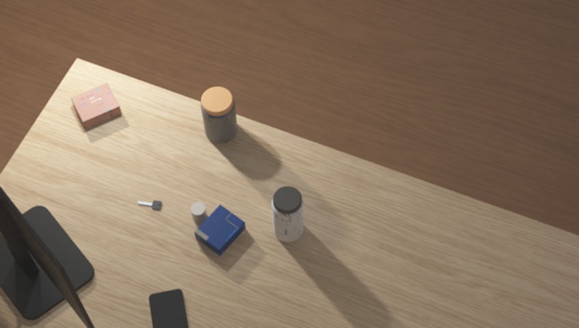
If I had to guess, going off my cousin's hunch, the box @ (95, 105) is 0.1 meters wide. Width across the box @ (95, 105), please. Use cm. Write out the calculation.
Distance ≈ 215.9 cm
Edge pixels: (77, 113), (114, 97)
Apparent size = √((114 - 77)² + (113 - 97)²) = 40 px
Focal length ≈ 960 px
Physical size = distance × apparent size / focal length = 215.9 × 40 / 960 = 9.0 cm
